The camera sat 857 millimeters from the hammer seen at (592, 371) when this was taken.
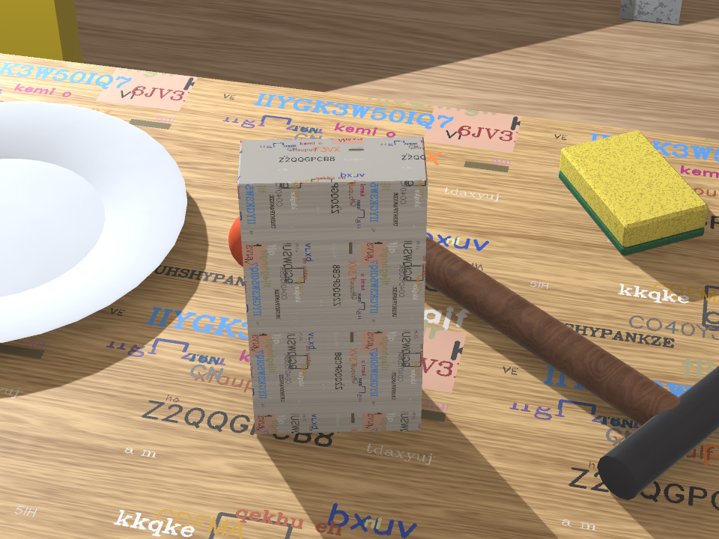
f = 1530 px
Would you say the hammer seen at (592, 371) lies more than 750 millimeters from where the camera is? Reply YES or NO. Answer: YES
